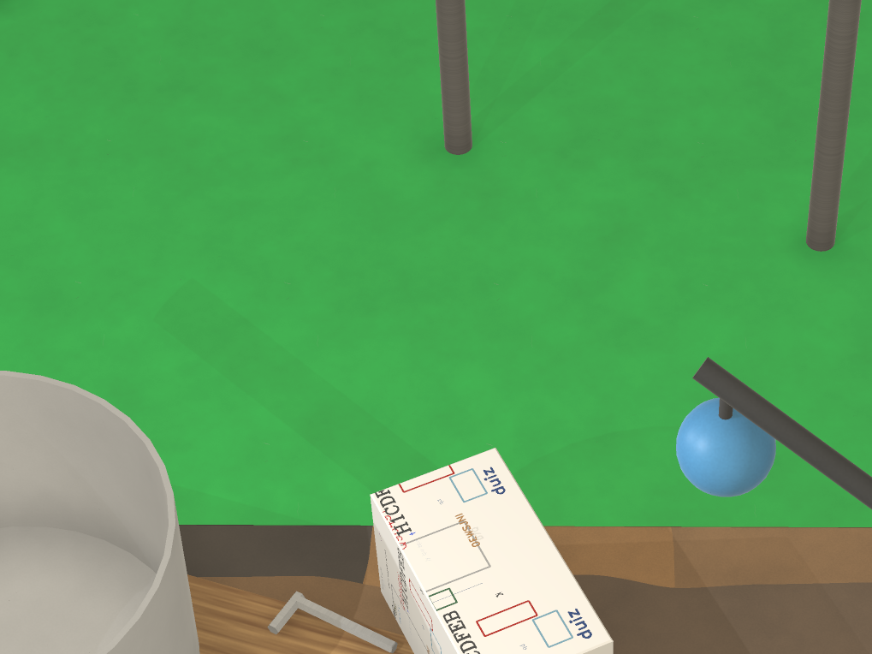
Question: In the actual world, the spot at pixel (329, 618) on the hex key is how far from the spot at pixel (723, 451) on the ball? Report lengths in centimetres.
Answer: 55.8

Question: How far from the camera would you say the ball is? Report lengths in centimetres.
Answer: 59.6

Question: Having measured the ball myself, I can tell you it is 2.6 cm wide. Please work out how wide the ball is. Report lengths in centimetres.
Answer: 2.6

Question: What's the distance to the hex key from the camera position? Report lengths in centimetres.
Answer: 113.2

